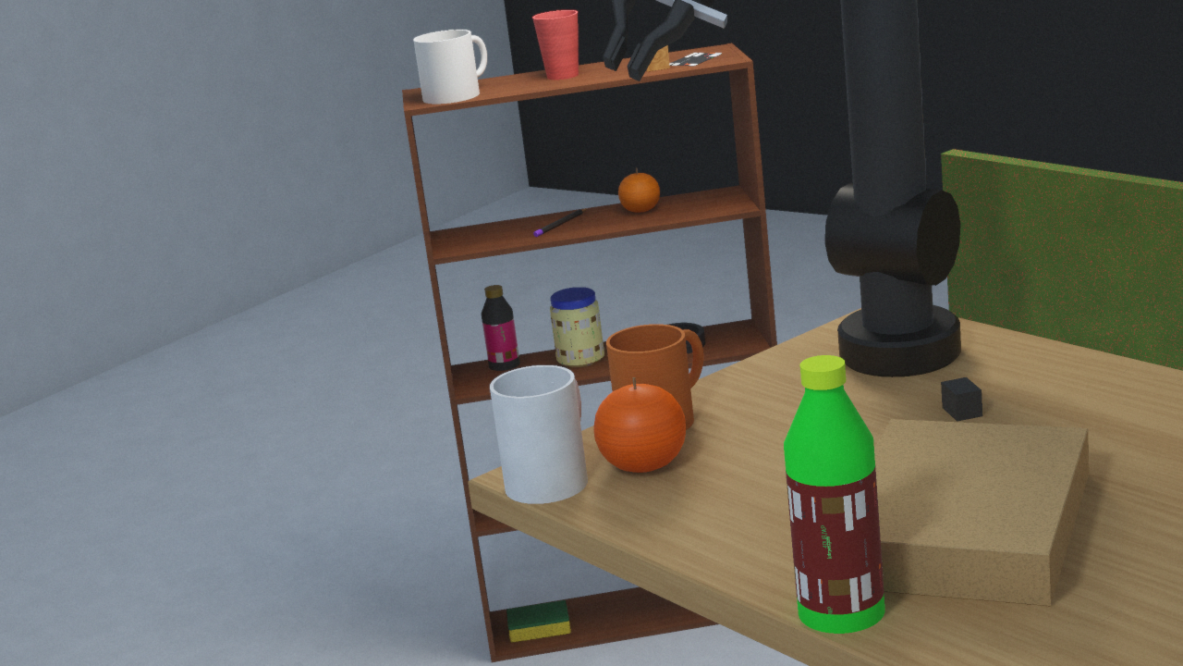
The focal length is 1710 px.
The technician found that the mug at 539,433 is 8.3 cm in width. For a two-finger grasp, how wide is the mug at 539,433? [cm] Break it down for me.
True size = 8.3 cm, as given
So the width is 8.3 cm.
